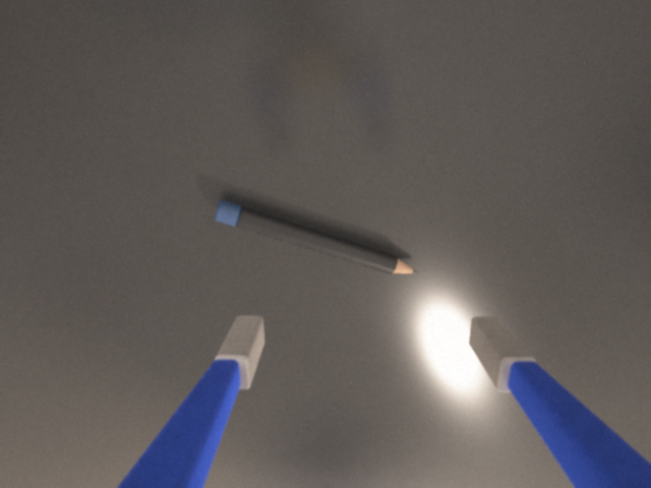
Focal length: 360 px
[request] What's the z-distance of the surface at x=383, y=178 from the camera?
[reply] 17.4 cm
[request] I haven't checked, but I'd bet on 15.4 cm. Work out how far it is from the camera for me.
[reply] 17.4 cm
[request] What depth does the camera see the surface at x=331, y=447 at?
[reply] 32.3 cm
